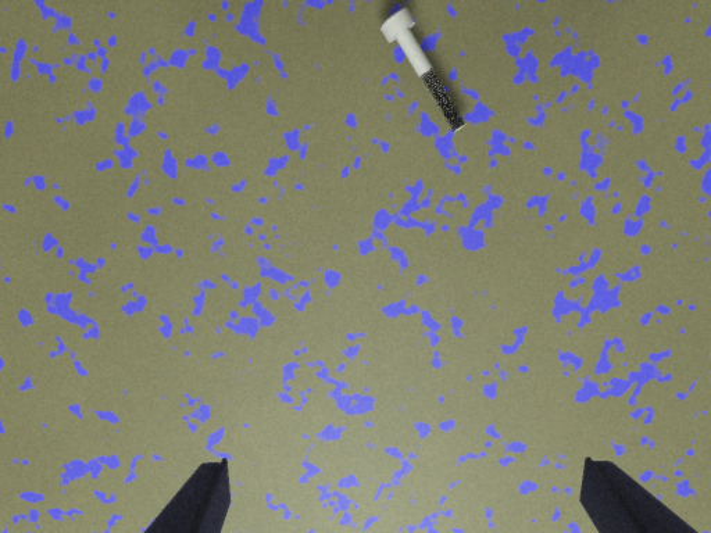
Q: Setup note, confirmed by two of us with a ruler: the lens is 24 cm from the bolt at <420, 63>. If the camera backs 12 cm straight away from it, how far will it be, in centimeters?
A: 36
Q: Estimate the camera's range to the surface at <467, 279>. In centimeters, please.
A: 27.8
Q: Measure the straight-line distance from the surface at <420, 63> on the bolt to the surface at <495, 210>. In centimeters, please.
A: 8.8
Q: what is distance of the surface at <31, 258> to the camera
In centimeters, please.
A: 28.2
